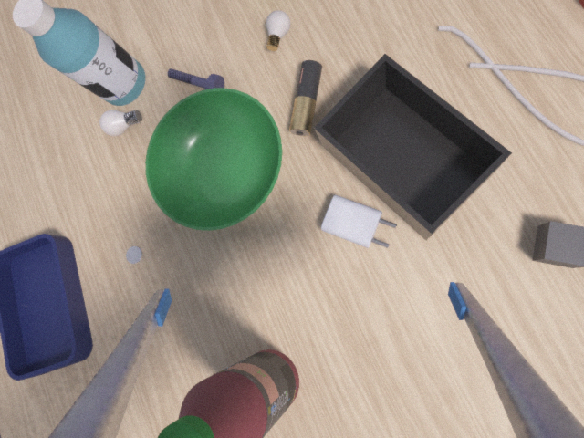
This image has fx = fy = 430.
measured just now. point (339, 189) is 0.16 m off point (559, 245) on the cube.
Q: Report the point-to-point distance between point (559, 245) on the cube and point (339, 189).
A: 0.16 m
